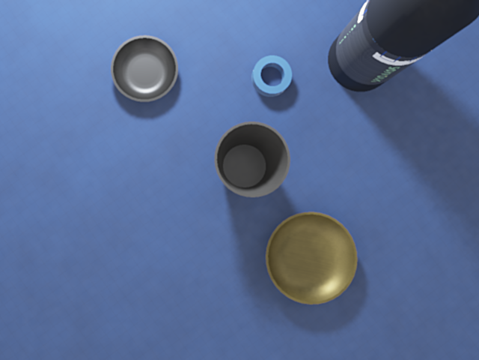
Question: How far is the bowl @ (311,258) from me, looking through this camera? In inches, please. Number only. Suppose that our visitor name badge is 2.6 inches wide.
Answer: 28.1

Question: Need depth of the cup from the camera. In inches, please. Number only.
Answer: 28.4

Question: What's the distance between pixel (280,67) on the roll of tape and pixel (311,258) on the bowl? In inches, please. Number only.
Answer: 10.1

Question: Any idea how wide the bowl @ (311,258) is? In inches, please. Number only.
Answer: 4.6

